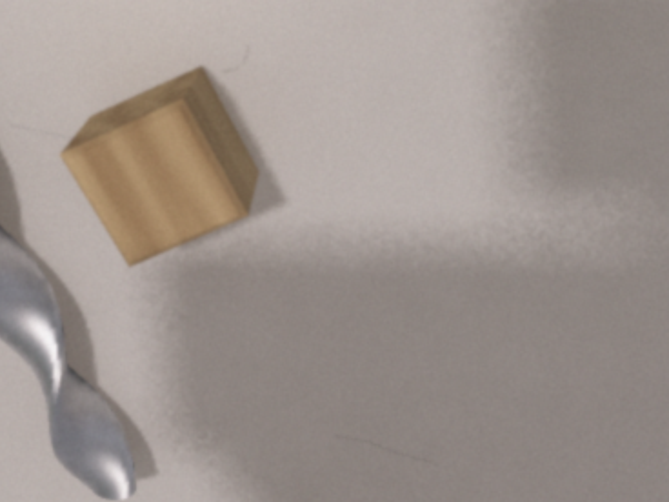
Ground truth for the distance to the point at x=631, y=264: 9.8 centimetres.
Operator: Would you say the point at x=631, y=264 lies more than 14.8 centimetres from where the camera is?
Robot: No.
